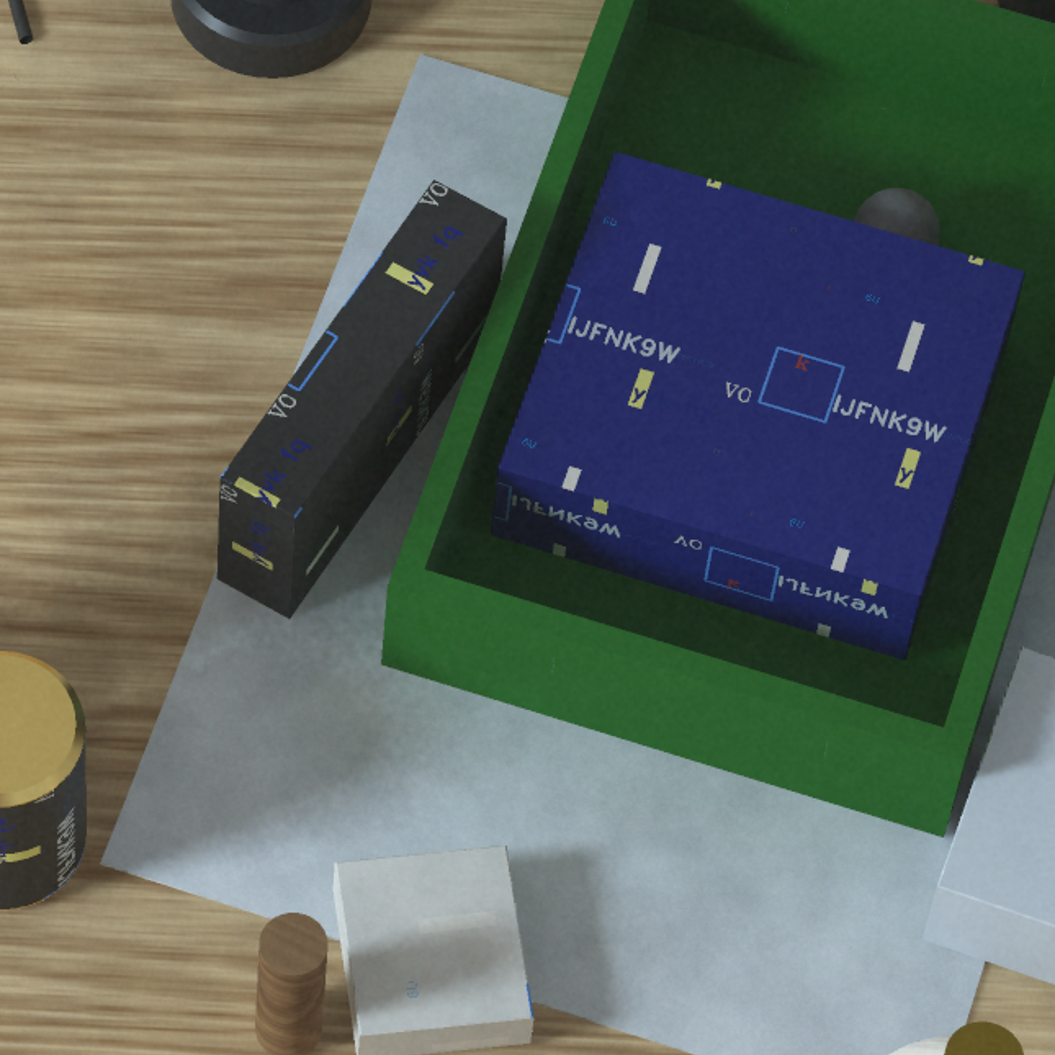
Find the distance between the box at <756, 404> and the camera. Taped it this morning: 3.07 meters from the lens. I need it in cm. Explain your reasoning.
Depth ≈ 307.0 cm (your figure)
So the depth is 307.0 cm.
